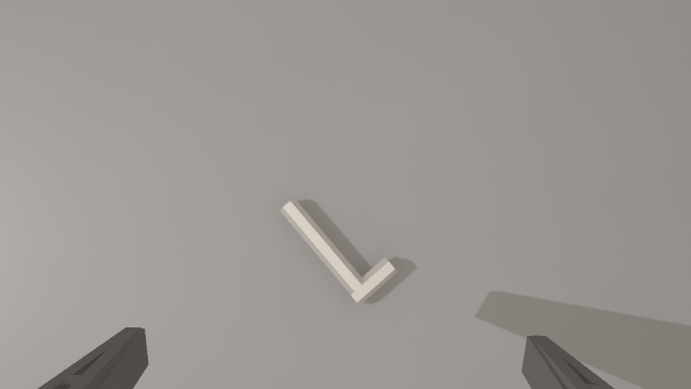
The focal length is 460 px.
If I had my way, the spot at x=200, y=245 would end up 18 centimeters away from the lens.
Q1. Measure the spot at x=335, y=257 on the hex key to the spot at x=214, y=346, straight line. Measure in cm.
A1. 6.3

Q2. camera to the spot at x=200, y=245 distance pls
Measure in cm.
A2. 19.9

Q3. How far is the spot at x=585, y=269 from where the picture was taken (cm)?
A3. 20.3

